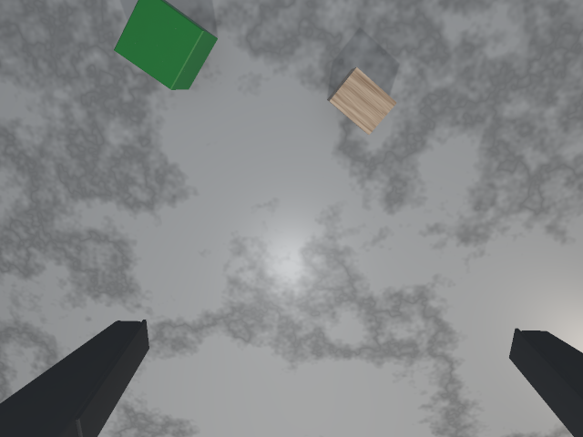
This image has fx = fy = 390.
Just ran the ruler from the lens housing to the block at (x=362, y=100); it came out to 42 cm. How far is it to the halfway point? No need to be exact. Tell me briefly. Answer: It works out to 21 cm.
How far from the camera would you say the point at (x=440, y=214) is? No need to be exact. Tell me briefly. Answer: That's 51 cm.
